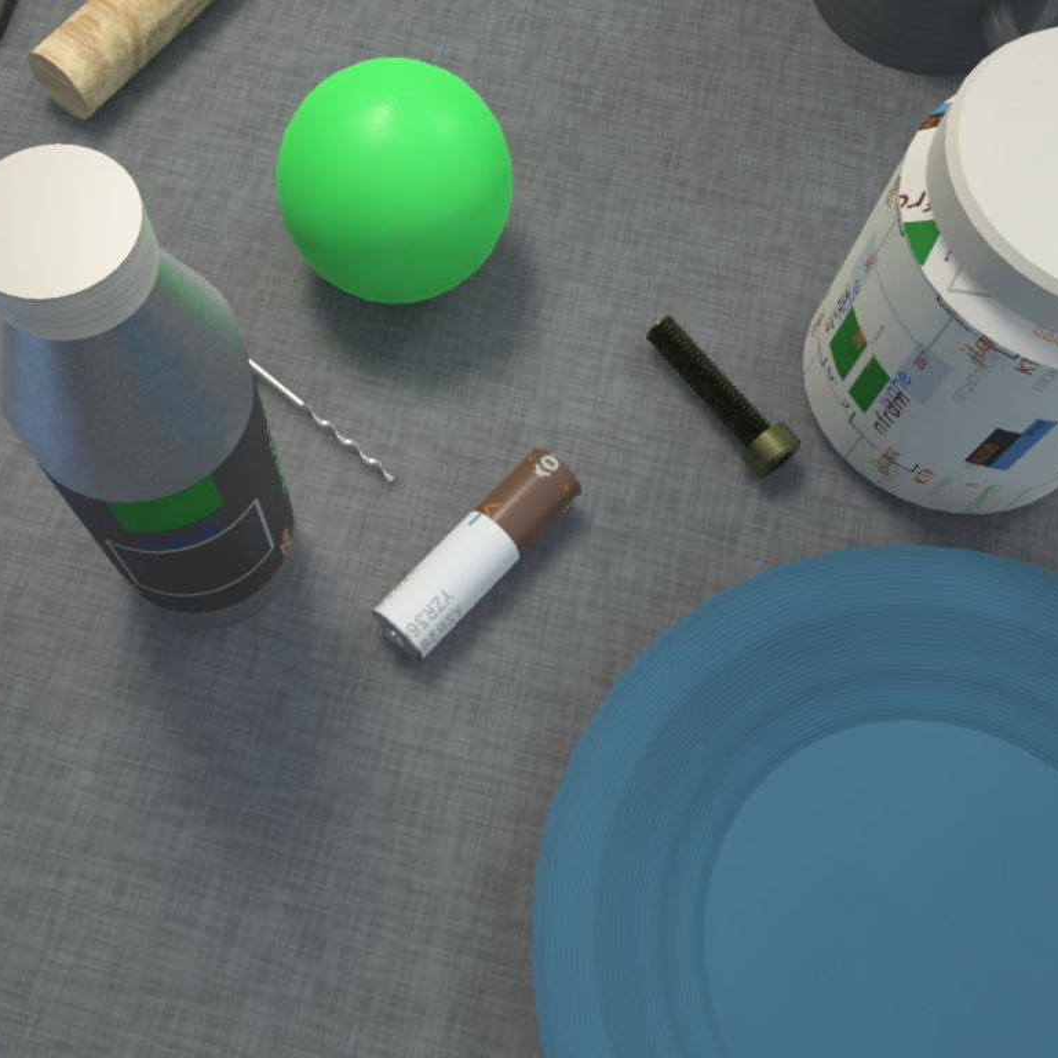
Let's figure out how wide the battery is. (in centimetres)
Around 2 centimetres.
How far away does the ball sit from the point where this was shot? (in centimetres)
Around 31 centimetres.
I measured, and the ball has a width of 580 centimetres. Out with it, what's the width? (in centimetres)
I think there's been a mix-up: it looks like 6 centimetres, not 580 centimetres.
